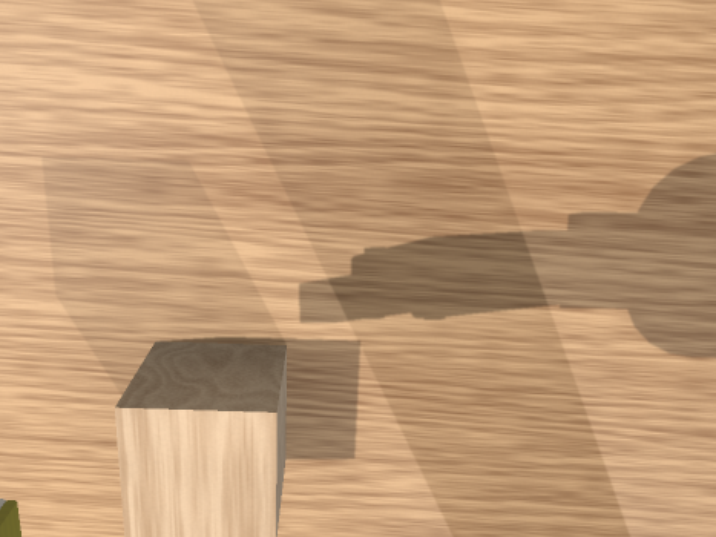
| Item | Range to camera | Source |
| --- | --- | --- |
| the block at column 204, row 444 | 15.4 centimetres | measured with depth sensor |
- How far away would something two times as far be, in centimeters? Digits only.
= 30.8
